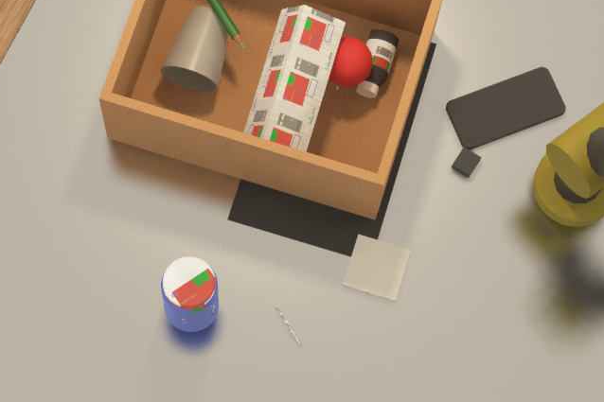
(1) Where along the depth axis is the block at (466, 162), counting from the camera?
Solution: about 2.72 metres
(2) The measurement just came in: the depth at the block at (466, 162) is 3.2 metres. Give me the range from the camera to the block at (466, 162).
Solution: 3.2 metres
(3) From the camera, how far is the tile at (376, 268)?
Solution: about 3.16 metres
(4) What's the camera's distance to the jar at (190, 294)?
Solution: about 2.98 metres
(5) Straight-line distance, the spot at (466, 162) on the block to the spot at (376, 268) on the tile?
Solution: about 0.24 metres
